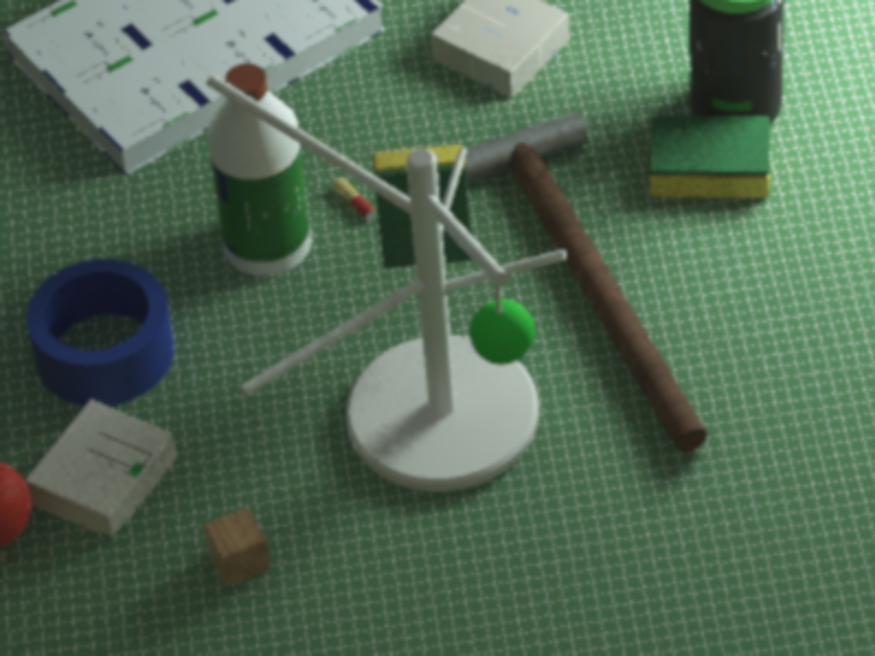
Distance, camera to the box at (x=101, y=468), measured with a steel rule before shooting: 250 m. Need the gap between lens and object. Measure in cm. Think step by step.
250 m can't be right, so I'll go by the picture.
Actual size ≈ 7.7 cm
Endpoints: (60, 436), (141, 499)
Size in pixels = √((141 − 60)² + (499 − 436)²) = 103 px
Focal length ≈ 3620 px
Distance = focal length × actual size / size in pixels = 3620 × 7.7 / 103 = 270.6 cm
